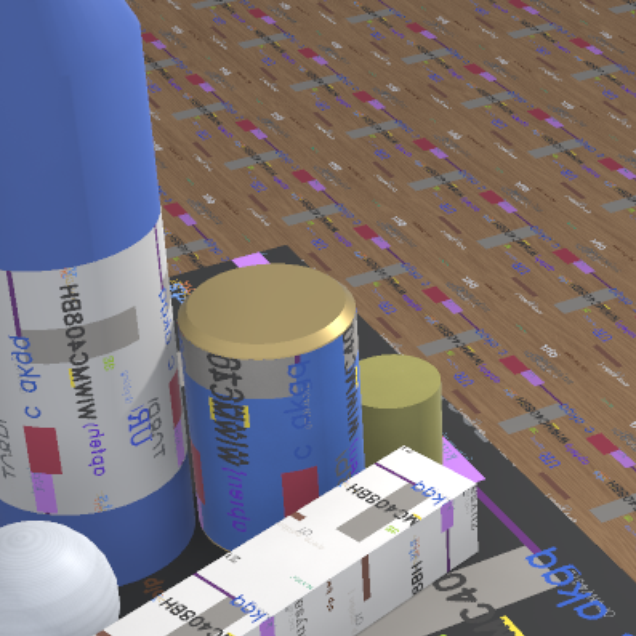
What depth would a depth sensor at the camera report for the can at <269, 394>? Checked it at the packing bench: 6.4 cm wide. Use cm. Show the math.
True size ≈ 6.4 cm (from the question)
Edge pixels: (187, 414), (359, 395)
Size in pixels = √((359 − 187)² + (414 − 395)²) = 173 px
Focal length ≈ 2000 px
Depth = focal length × true size ÷ size in pixels = 2000 × 6.4 ÷ 173 = 74.0 cm
